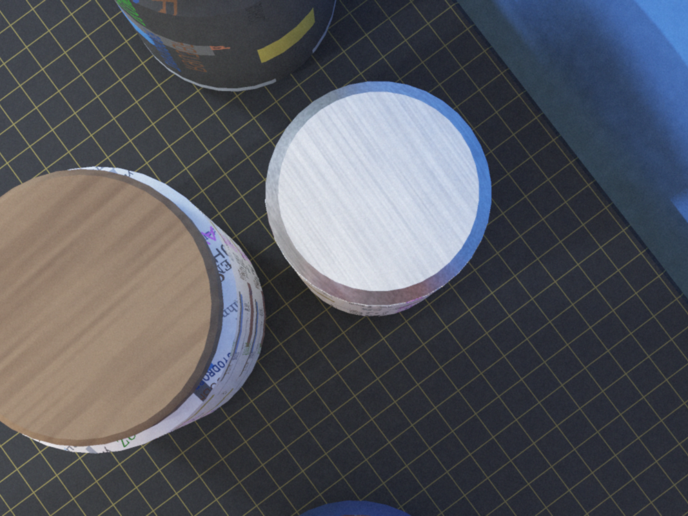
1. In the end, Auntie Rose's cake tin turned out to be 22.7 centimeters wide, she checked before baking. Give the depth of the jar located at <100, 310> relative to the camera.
32.7 centimeters
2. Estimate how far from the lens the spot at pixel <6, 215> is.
32.9 centimeters
